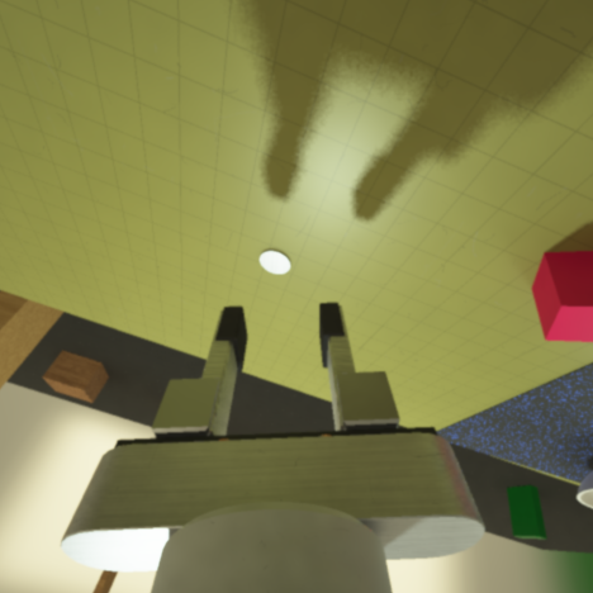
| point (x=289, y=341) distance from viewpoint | 0.328 m |
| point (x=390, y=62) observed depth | 0.134 m |
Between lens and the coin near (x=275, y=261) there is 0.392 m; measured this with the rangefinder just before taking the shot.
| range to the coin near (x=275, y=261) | 0.392 m |
